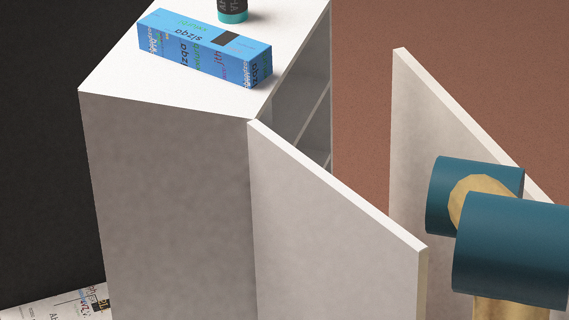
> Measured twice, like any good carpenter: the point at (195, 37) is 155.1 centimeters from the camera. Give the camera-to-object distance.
155.1 centimeters.
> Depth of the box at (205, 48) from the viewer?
Around 153.6 centimeters.
